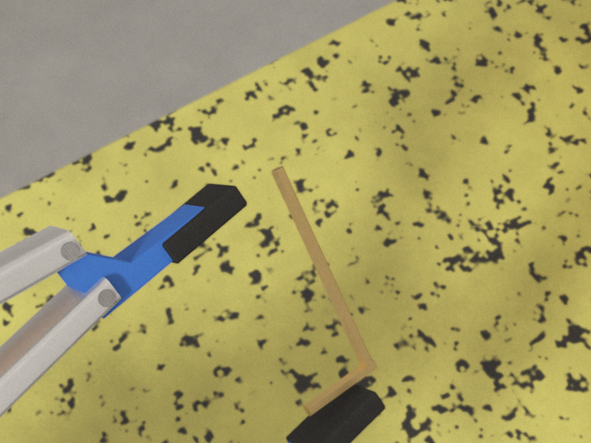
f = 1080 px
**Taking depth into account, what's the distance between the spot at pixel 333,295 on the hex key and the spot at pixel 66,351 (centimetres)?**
About 8.2 cm.

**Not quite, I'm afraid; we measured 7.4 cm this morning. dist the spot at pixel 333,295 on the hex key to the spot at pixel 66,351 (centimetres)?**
7.4 cm.

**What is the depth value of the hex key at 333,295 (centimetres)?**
About 28.1 cm.

